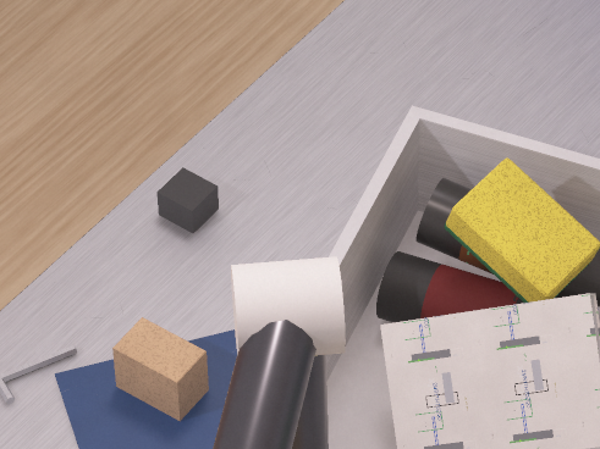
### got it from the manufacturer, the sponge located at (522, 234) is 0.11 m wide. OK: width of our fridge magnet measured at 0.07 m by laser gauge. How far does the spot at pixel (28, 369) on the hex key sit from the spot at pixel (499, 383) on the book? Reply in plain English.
The vector from the spot at pixel (499, 383) on the book to the spot at pixel (28, 369) on the hex key has a length of 0.41 m.

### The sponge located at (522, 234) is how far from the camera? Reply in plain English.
Relative to the camera, the sponge located at (522, 234) sits at a depth of 2.38 m.

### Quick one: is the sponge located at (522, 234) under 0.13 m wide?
yes

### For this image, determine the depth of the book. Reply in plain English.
The depth of the book is 2.33 m.

